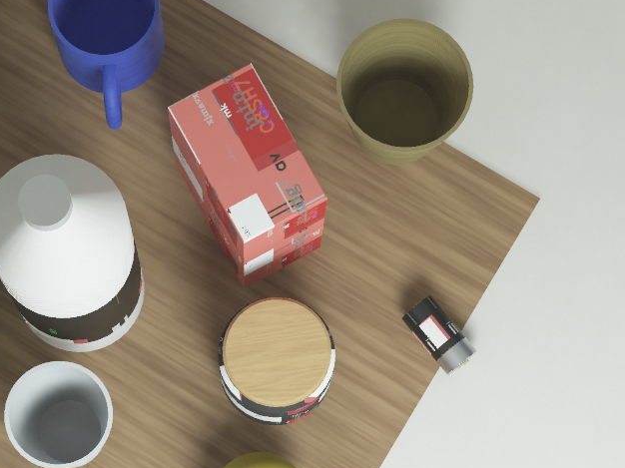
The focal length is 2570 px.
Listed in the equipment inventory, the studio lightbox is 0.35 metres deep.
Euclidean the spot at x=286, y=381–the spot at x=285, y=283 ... 0.13 metres
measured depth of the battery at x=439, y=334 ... 1.74 metres
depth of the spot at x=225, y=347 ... 1.66 metres
